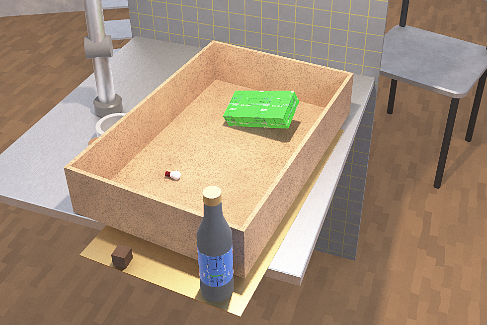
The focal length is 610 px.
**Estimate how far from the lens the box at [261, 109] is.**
1.451 meters

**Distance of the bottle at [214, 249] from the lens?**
1 meter

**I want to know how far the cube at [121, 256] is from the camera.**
1.125 meters

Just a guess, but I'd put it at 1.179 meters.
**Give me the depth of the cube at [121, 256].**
1.125 meters

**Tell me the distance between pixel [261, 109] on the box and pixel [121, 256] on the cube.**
0.497 meters

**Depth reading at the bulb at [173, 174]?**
1.333 meters

